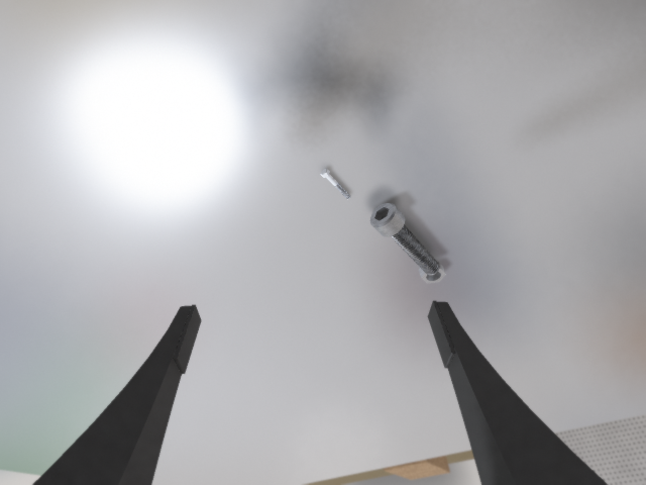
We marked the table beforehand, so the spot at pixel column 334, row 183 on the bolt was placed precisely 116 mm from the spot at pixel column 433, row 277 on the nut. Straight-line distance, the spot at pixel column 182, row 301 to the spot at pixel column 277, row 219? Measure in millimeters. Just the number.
121
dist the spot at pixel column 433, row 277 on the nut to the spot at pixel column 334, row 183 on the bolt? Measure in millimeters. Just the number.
116
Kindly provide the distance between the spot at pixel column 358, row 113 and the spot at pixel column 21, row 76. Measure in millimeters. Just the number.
157
